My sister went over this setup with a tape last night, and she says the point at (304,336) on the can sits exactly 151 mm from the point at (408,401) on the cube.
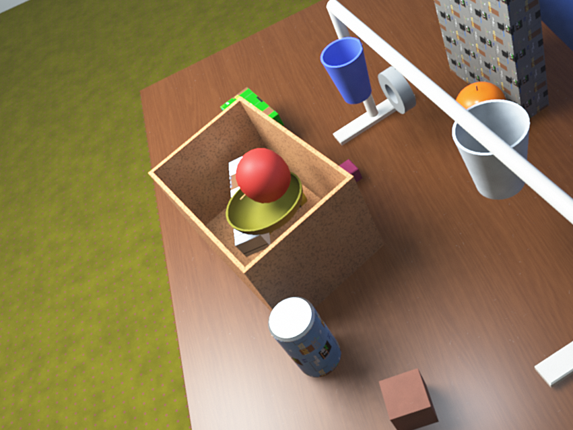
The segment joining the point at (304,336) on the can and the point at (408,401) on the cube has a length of 151 mm.
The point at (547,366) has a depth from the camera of 807 mm.
